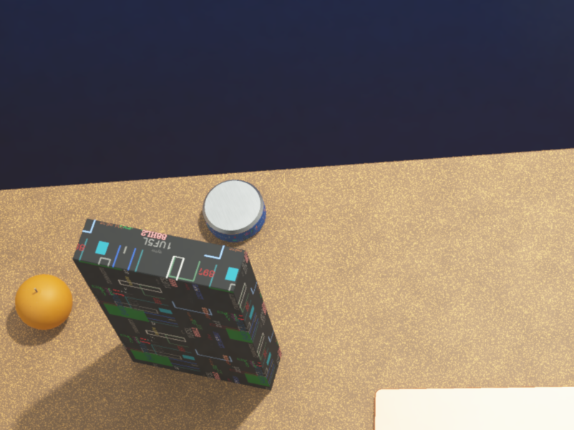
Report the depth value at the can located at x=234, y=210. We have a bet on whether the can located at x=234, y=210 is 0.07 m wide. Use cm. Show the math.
Physical span: about 8.2 cm
Endpoints: (205, 220), (263, 201)
Span in pixels = sqrt((263 - 205)^2 + (220 - 201)^2) = 61 px
Focal length: about 1570 px
Distance = focal length * physical span / span in pixels = 1570 * 8.2 / 61 = 211.0 cm
